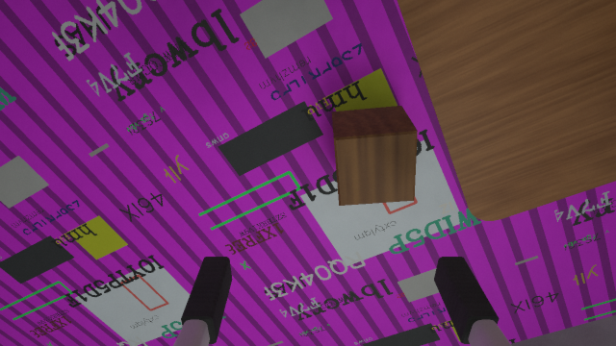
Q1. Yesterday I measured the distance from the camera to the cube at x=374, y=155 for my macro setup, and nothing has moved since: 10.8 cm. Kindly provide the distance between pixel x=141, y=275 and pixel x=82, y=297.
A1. 3.8 cm.

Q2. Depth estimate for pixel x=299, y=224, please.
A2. 15.3 cm.

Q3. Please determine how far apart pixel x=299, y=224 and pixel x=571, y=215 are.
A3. 11.2 cm.

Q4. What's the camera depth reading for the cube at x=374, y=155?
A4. 10.8 cm.

